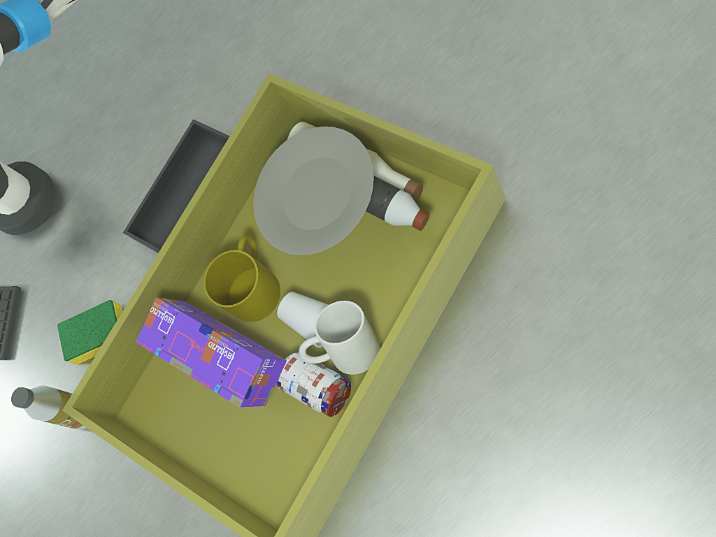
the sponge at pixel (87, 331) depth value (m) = 1.42
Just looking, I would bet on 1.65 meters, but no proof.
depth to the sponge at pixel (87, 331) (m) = 1.42
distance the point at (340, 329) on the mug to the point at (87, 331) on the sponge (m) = 0.44
